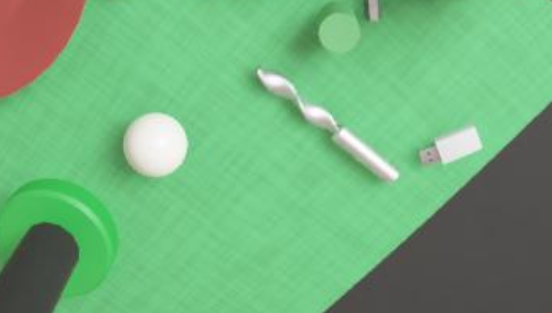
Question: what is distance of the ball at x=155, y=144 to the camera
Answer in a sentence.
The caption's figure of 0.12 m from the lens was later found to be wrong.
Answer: The ball at x=155, y=144 sits 0.38 m from the camera.

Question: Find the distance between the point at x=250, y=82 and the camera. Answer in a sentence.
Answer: The range from the camera to the point at x=250, y=82 is 0.4 m.

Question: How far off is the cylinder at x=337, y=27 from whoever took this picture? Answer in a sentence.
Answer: The cylinder at x=337, y=27 is at a depth of 0.35 m.

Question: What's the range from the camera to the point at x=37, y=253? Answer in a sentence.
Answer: In camera coordinates, the point at x=37, y=253 has a depth of 0.39 m.

